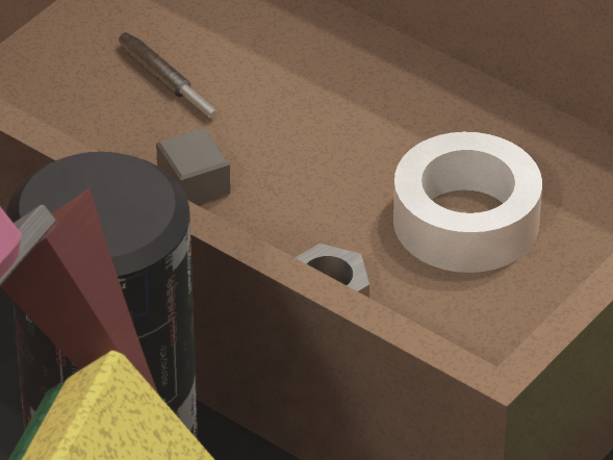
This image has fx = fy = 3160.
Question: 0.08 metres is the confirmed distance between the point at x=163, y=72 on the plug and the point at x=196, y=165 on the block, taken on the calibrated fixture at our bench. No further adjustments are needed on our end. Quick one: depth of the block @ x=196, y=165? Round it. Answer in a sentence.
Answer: Seen from the camera, the block @ x=196, y=165 lies at a depth of 1.4 metres.

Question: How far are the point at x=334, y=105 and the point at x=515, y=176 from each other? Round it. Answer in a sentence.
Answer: The vector from the point at x=334, y=105 to the point at x=515, y=176 has a length of 0.11 metres.

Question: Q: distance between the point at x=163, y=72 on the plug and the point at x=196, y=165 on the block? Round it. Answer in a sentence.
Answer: The Euclidean distance from the point at x=163, y=72 on the plug to the point at x=196, y=165 on the block measures 0.08 metres.

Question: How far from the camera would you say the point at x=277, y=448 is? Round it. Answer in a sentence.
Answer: In camera coordinates, the point at x=277, y=448 has a depth of 1.32 metres.

